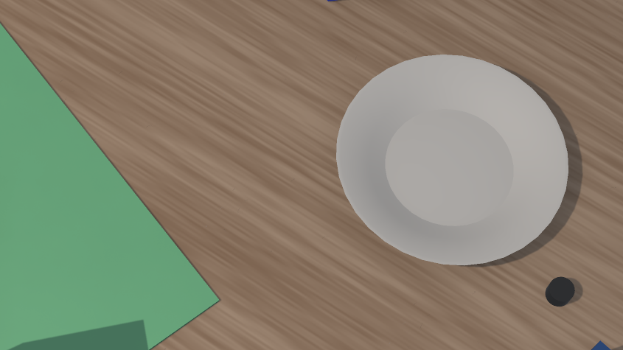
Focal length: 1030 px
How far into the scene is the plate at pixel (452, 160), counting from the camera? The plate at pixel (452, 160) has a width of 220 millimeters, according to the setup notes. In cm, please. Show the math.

True size = 22.0 cm, as given
Edges: (336, 159), (567, 159)
Size in the image = 567 - 336 = 231 px
Distance from the camera = focal length × true size / size in the image = 1030 × 22.0 / 231 = 98.1 cm
